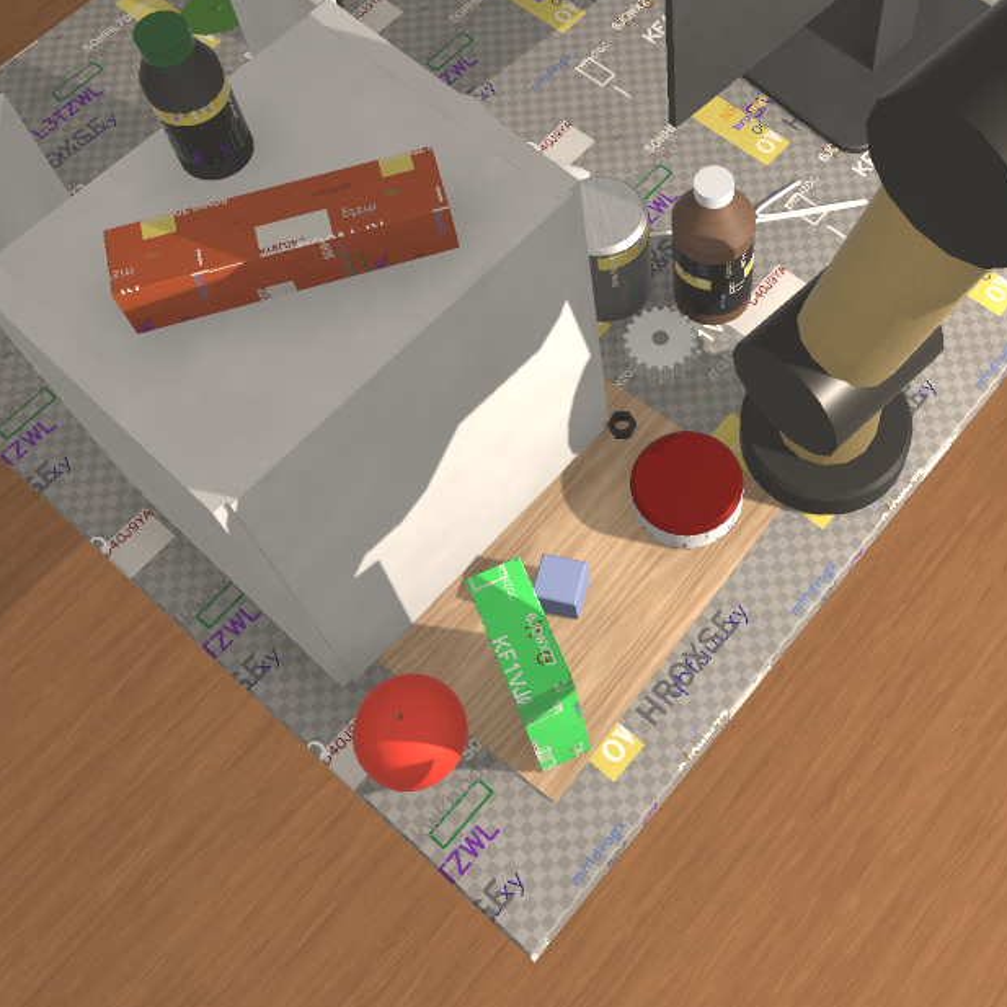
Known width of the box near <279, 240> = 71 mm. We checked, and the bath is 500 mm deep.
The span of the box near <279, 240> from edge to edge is 71 mm.
